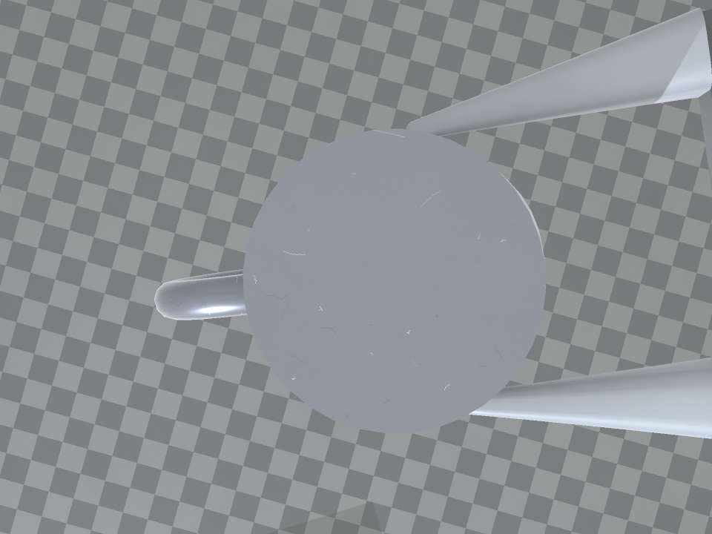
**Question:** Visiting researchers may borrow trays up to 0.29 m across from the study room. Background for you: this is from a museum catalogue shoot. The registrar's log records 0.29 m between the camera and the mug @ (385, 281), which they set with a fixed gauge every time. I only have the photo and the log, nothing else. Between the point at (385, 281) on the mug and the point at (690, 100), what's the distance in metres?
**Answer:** 0.346 m

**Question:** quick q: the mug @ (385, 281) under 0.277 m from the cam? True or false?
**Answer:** False

